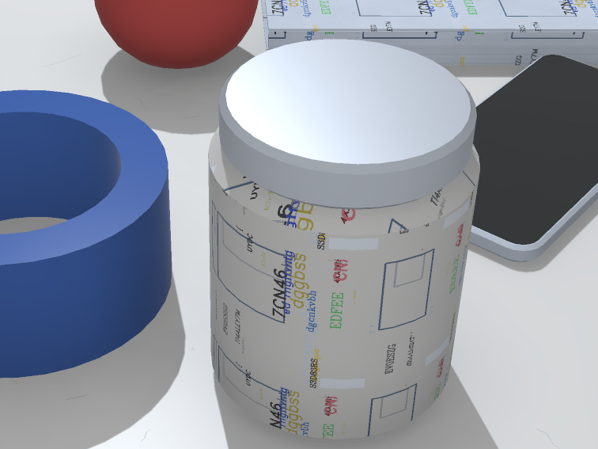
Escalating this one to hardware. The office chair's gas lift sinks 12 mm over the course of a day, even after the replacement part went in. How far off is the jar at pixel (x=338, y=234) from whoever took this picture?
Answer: 329 mm
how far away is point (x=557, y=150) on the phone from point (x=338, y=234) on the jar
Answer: 214 mm
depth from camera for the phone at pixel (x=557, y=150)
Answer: 515 mm
